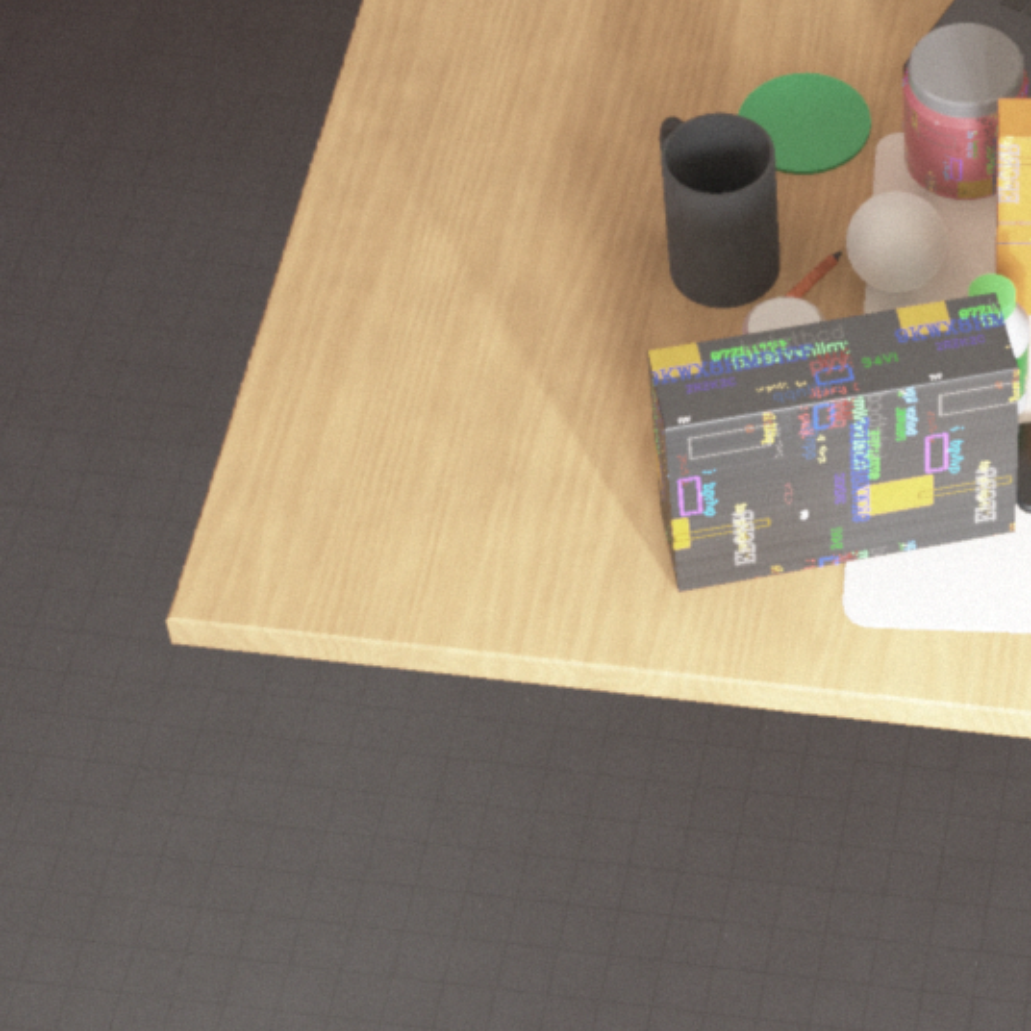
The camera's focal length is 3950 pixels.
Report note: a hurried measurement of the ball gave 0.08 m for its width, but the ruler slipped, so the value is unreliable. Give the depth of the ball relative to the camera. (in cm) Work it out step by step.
True size ≈ 6.4 cm
Edge pixels: (847, 242), (945, 242)
Size in pixels = 945 - 847 = 98 px
Distance = focal length * true size / size in pixels = 3950 * 6.4 / 98 = 258.0 cm
